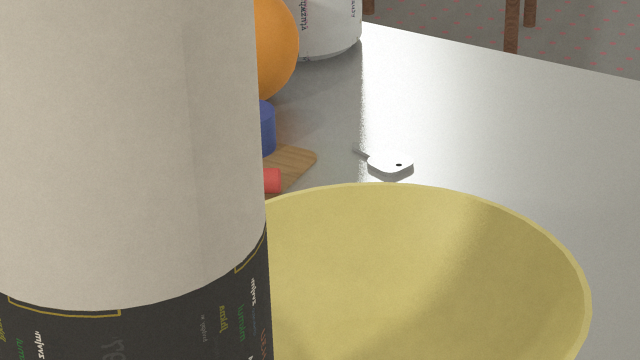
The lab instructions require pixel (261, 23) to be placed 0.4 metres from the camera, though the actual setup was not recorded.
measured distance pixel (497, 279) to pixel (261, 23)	0.24 metres.
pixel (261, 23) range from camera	0.74 metres.
